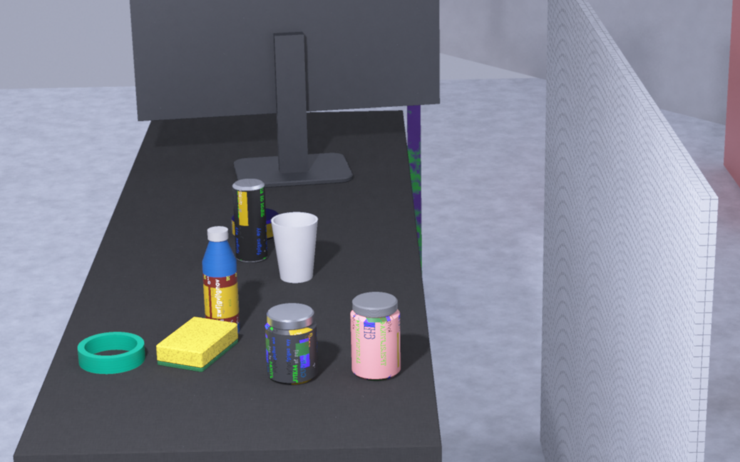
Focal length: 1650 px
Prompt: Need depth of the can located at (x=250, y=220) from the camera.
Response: 8.9 ft

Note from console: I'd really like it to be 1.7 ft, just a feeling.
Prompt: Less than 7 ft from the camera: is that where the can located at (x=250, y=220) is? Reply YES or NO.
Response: NO

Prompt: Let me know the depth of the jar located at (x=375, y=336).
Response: 7.5 ft

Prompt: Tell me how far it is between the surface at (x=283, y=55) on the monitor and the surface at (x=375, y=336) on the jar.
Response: 3.2 ft

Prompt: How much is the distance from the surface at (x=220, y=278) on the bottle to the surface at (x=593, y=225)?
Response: 2.6 ft

